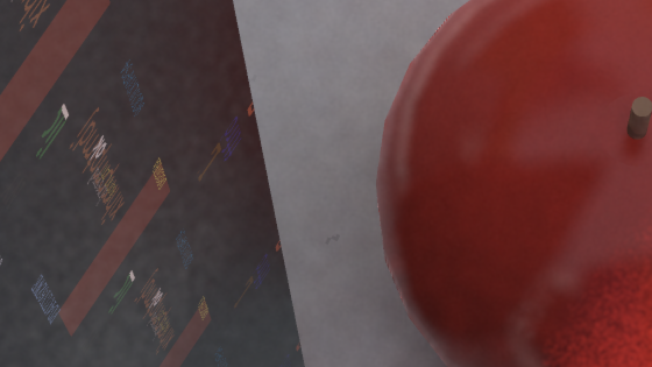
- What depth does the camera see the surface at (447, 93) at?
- about 39.5 cm
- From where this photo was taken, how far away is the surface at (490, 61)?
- about 39.2 cm
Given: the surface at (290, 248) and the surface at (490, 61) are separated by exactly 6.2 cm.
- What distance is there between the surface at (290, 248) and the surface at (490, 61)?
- 6.2 cm
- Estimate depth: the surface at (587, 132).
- about 38.3 cm
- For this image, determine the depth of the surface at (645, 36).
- about 38.8 cm
